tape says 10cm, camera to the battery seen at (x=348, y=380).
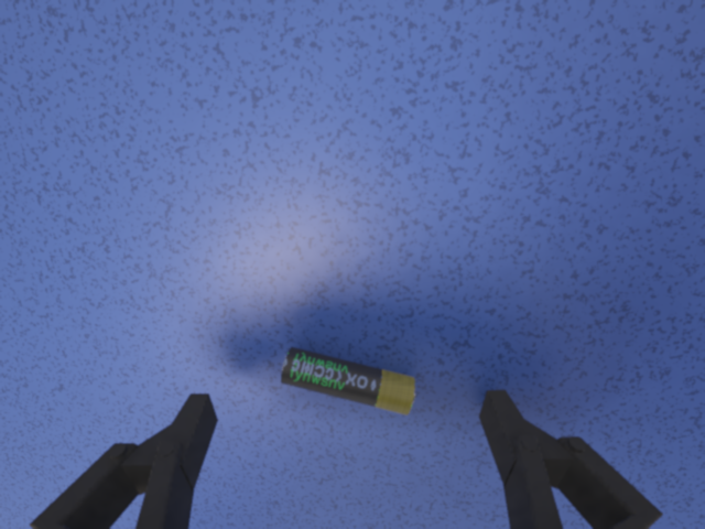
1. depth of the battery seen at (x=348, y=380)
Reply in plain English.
The stated value is 10cm.
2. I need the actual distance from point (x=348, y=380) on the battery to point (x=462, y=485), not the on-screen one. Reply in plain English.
I get 6.3cm.
